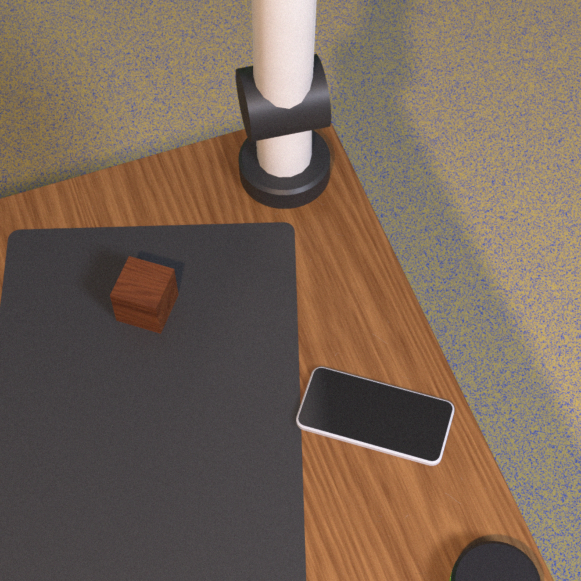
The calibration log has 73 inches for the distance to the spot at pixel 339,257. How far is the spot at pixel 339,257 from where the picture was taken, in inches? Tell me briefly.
It's 73 inches.
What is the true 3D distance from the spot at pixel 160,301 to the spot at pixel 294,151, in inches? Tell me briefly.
Straight line: 12 inches.
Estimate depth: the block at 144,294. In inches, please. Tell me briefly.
It's 69 inches away.
